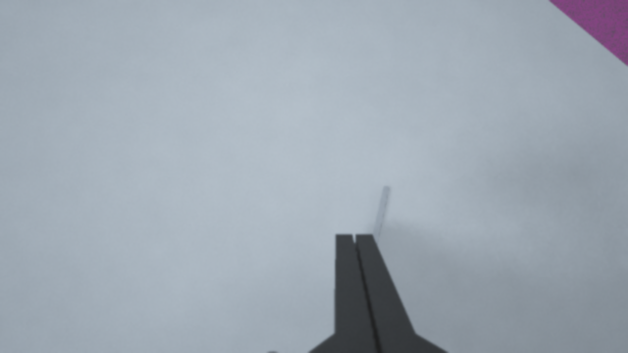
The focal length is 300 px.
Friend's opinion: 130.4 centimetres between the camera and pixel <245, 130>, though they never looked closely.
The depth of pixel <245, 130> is 14.6 centimetres.
